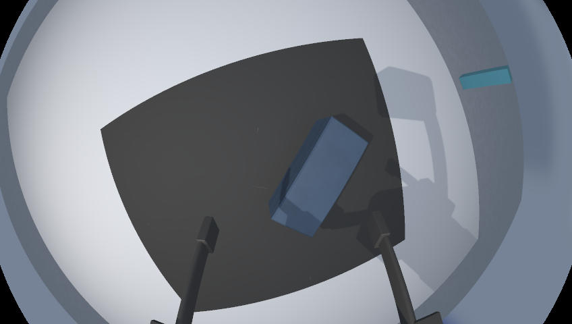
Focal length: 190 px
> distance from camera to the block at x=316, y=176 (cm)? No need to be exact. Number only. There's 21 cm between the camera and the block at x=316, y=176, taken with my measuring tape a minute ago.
21
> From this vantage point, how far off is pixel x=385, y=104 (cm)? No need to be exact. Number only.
28
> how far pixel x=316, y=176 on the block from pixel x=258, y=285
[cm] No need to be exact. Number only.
23
